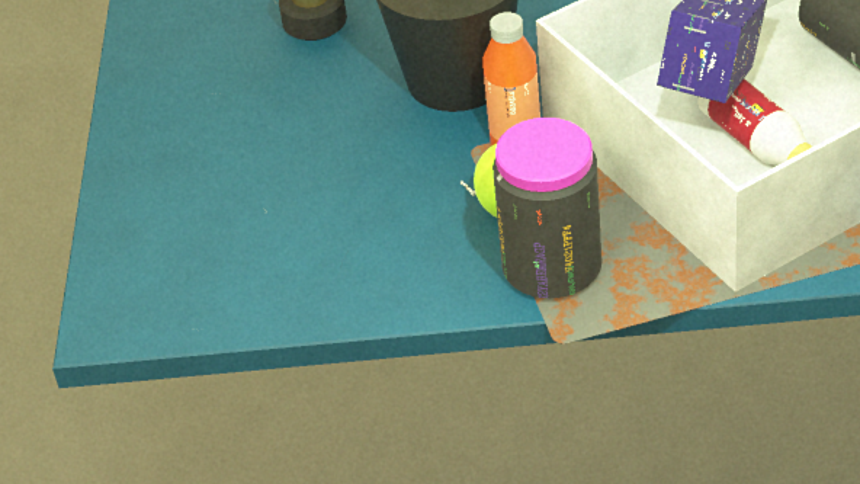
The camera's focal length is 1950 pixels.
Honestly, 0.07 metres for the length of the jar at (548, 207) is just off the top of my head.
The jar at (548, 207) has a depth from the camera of 1.64 metres.
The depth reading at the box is 1.76 metres.
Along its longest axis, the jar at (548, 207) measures 0.16 metres.
